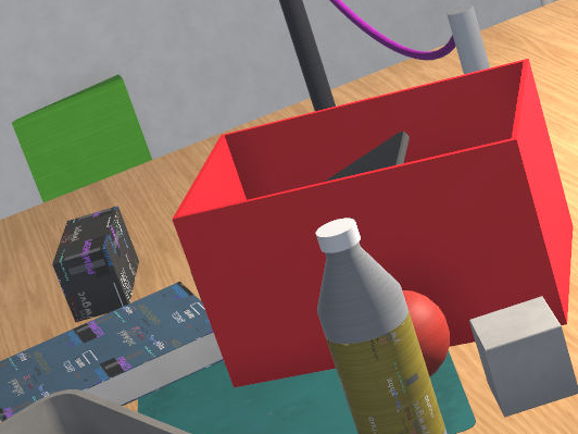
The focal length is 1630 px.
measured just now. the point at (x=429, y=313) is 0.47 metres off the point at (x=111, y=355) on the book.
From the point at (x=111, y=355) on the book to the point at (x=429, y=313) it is 0.47 metres.
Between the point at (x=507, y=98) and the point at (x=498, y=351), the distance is 0.459 metres.
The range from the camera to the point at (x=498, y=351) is 1.679 metres.
